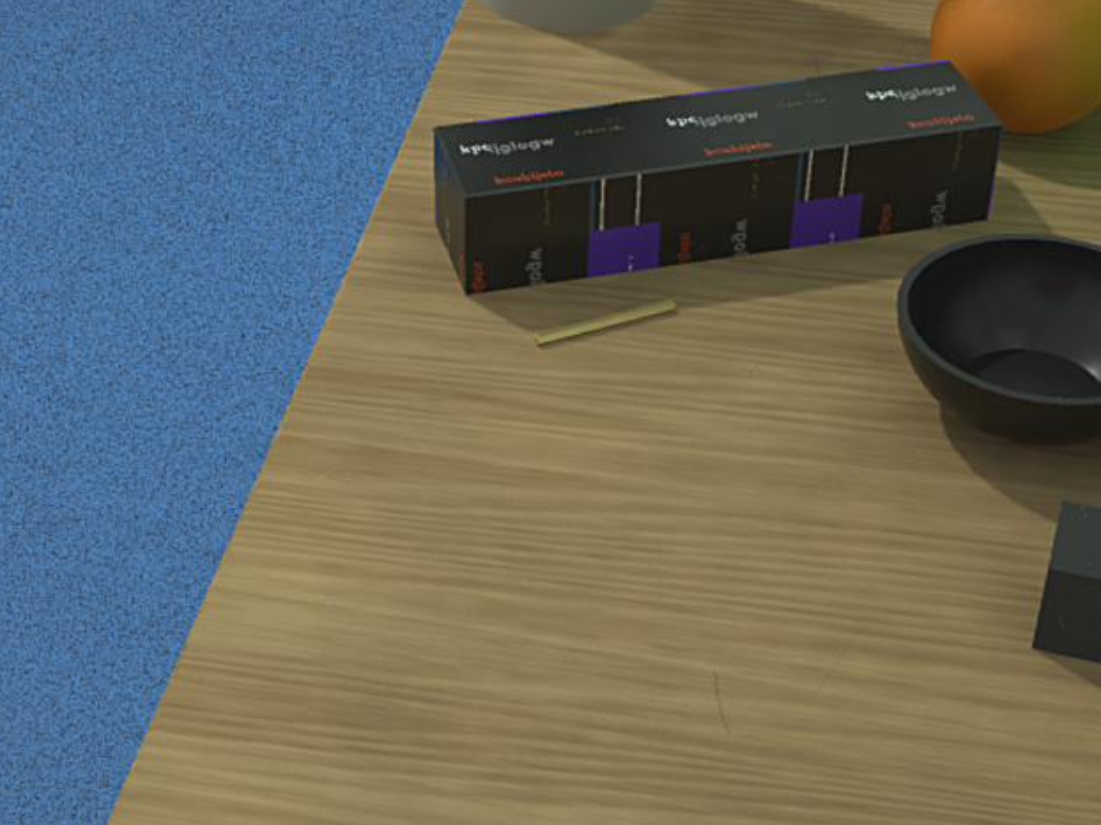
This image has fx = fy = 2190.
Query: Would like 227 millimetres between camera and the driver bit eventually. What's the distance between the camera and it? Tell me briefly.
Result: 703 millimetres from the camera.
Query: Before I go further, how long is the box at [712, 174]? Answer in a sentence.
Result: It's about 190 millimetres long.
